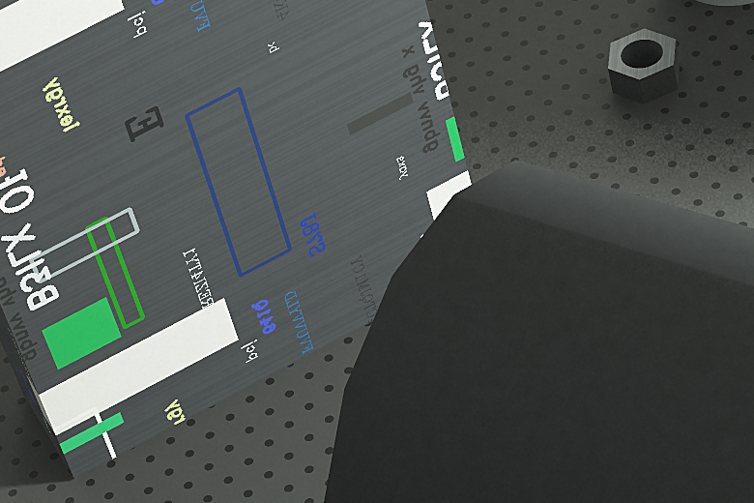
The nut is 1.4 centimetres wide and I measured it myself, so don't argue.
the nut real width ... 1.4 centimetres
